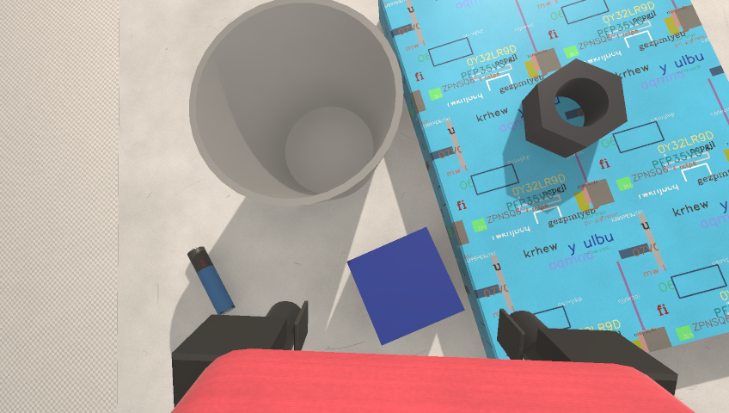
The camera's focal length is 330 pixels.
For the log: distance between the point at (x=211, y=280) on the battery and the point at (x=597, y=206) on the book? My estimate is 22 cm.
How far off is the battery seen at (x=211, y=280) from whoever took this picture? The depth is 20 cm.
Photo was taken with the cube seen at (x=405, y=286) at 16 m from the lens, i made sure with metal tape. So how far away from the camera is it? About 16 cm, going by the photo. Is 16 m a typo?
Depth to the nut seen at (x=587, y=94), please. 17 cm or so.
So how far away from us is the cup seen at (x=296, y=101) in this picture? About 20 cm from the camera.
